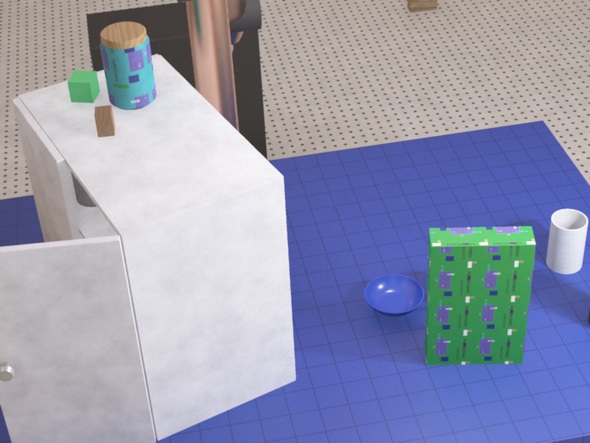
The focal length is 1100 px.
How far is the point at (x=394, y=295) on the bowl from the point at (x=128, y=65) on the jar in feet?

2.4 ft

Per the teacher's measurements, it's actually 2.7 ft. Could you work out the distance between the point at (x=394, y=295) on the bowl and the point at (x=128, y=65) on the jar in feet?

2.7 ft

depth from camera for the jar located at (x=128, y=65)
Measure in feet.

7.2 ft

